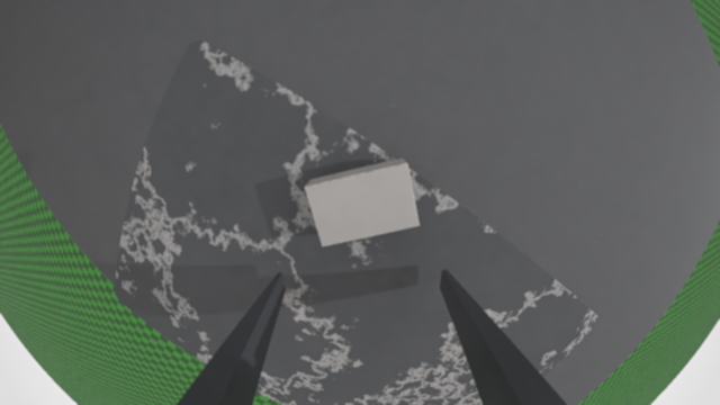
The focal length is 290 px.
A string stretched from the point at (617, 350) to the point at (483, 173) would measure 0.322m.
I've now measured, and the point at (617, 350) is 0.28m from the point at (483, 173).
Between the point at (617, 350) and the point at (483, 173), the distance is 0.28m.
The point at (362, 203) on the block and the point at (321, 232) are 0.025m apart.
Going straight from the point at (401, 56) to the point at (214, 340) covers 0.229m.
